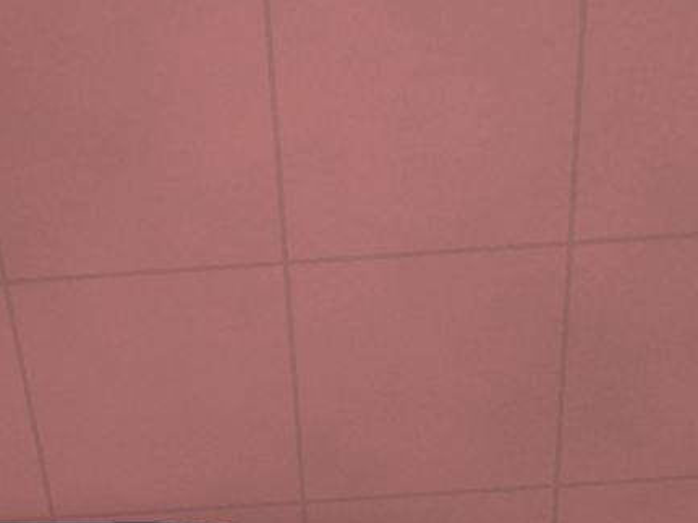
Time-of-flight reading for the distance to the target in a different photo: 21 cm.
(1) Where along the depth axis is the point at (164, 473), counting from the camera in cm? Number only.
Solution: 10
